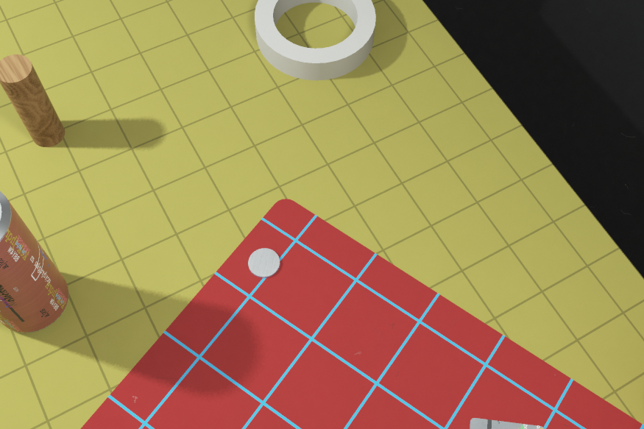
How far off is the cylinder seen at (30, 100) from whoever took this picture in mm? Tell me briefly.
The cylinder seen at (30, 100) sits 594 millimetres from the camera.

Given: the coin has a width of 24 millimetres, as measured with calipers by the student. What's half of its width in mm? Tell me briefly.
It works out to 12 millimetres.

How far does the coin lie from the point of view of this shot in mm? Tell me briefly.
The camera sees the coin at a depth of 604 millimetres.

